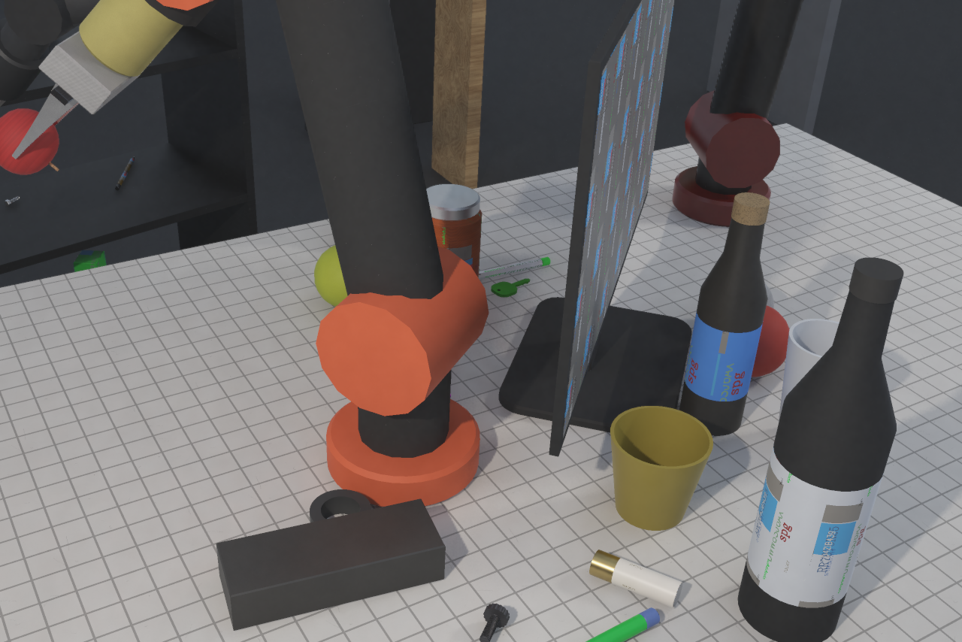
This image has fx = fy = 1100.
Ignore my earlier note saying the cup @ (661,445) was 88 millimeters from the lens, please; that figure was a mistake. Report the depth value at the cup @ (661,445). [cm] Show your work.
Real size ≈ 10.4 cm
Edges: (661, 407), (661, 530)
Apparent size = 530 - 407 = 123 px
Distance from the camera = focal length · real size / apparent size = 1100 · 10.4 / 123 = 93.0 cm
